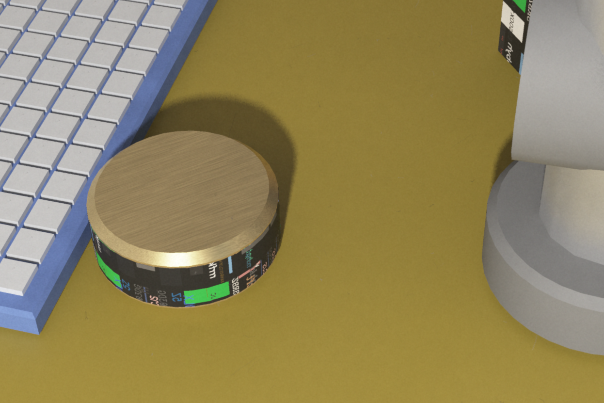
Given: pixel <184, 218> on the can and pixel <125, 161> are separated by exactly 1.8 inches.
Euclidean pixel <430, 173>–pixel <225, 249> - 4.9 inches
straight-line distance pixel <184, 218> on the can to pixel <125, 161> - 1.8 inches
